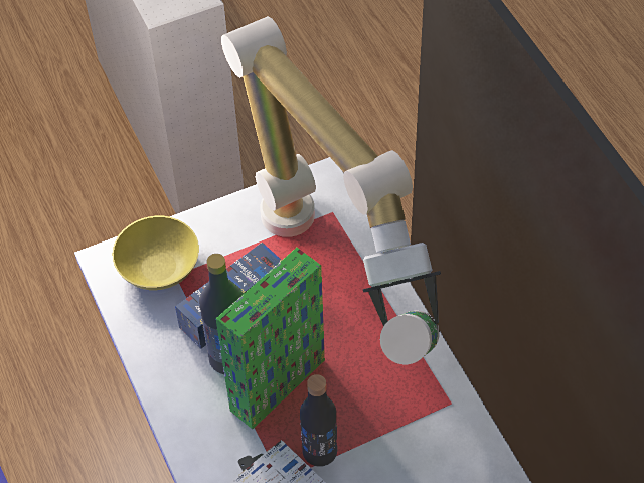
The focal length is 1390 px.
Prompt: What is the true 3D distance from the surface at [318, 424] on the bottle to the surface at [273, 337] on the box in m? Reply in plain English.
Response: approx 0.16 metres

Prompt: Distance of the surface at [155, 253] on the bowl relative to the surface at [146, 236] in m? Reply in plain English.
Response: Somewhere around 0.03 metres.

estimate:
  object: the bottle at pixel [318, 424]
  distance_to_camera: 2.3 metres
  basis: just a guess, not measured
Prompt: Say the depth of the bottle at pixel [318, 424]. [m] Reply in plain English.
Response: That's 2.25 metres.

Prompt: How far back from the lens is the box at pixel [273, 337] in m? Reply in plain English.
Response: About 2.25 metres from the camera.

